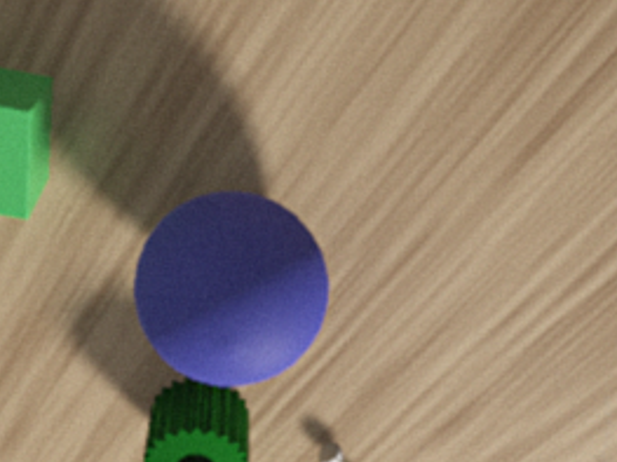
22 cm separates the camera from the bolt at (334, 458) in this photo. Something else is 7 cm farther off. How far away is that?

29 cm

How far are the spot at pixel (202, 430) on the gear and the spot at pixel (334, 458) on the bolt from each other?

4.8 cm

